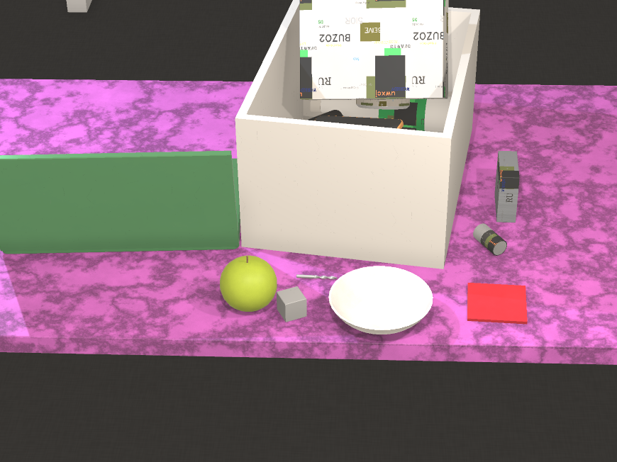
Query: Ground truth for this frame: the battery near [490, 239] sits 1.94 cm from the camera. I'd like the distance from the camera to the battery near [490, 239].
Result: That 1.94 cm doesn't fit this picture. I'd estimate 1.94 meters.
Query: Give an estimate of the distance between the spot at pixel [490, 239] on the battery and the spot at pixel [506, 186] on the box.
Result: 0.09 meters
